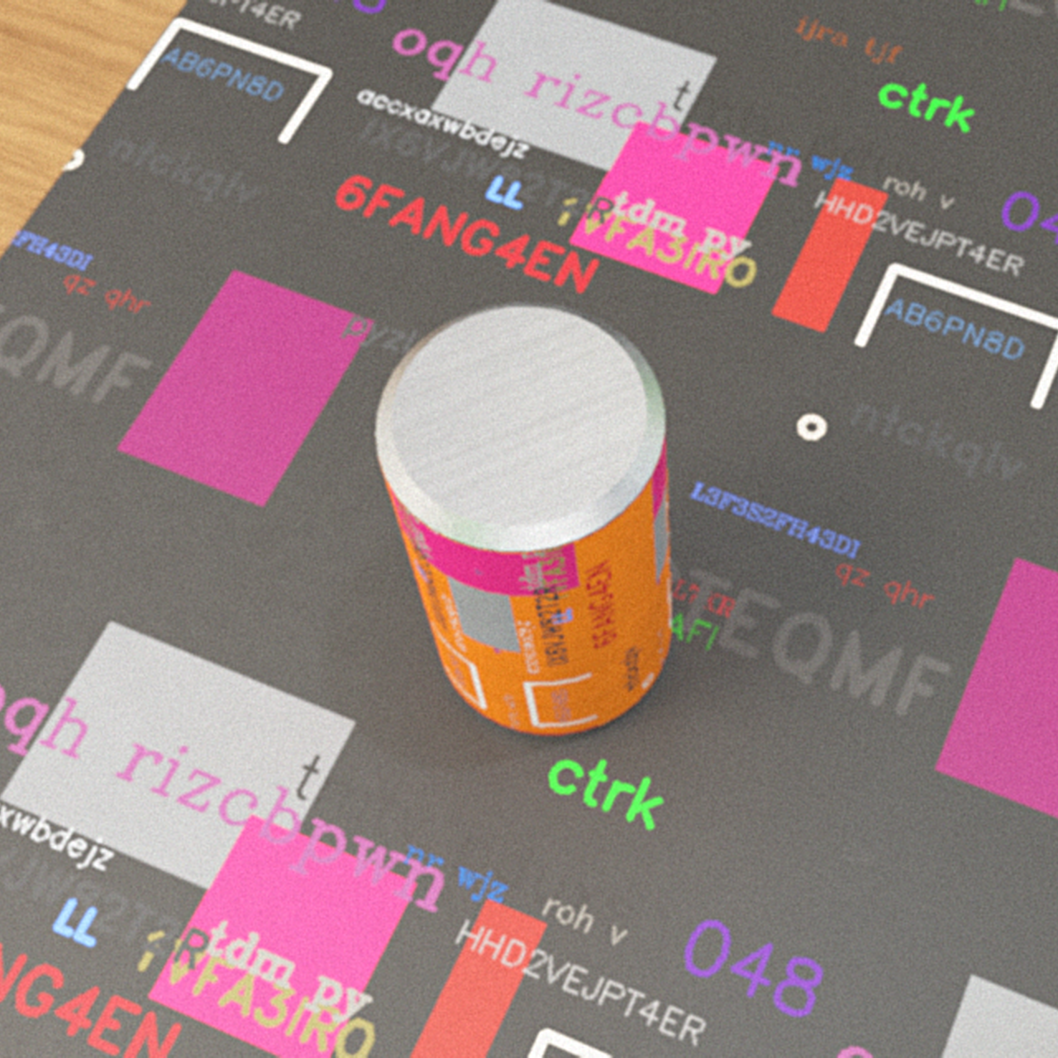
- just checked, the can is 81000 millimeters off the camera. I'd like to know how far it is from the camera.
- It looks closer to 410 millimeters, so I'd double-check that 81000 millimeters.
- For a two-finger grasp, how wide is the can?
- 63 millimeters
